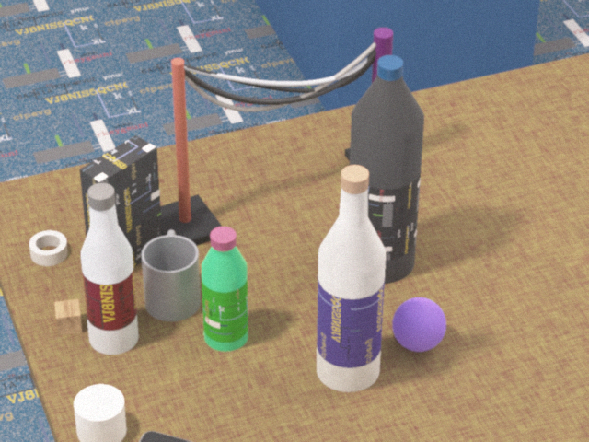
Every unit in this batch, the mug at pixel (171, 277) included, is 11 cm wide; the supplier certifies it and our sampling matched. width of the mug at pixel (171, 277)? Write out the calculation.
Real size = 11.0 cm, as given
There's nothing to calculate: the width is 11.0 cm.
